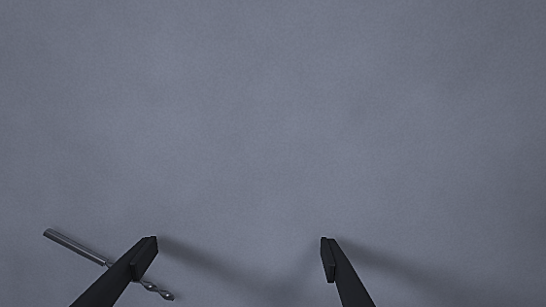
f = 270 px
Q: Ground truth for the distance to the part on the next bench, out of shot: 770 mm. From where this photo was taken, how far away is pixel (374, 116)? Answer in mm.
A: 95 mm
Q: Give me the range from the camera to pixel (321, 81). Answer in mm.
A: 92 mm
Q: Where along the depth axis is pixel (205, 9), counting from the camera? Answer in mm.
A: 86 mm
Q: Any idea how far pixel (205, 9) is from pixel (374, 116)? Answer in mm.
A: 66 mm
